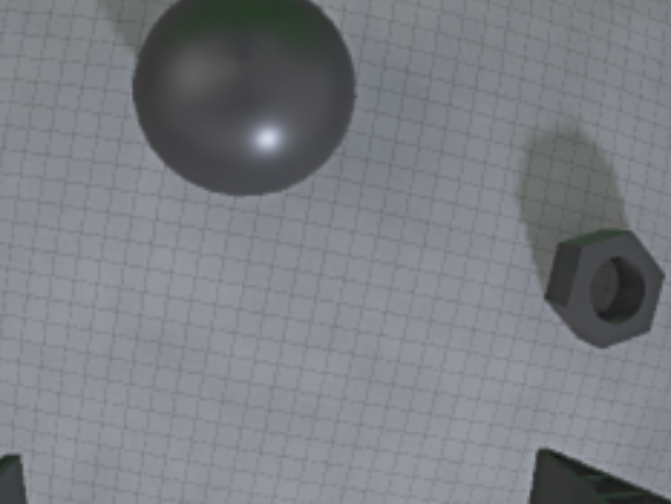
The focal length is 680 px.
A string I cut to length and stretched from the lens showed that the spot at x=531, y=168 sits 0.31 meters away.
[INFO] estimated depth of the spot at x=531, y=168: 0.31 meters
